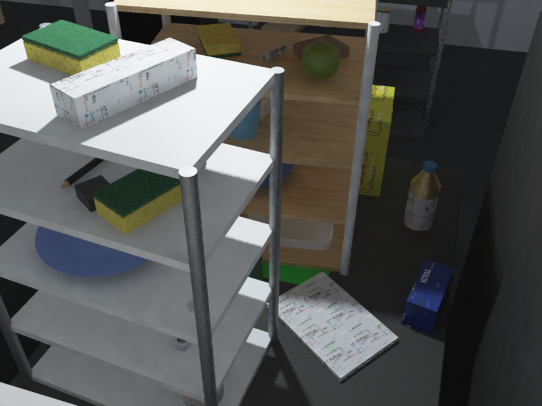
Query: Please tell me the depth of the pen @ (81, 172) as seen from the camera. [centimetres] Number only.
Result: 83.1
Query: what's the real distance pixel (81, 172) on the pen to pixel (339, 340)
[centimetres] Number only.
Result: 59.1
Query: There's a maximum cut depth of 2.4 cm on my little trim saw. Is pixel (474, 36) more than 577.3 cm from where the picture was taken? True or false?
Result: false
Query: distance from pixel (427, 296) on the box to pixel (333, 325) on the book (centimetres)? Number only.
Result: 19.3
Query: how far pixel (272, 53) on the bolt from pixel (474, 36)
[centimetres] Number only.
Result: 304.5
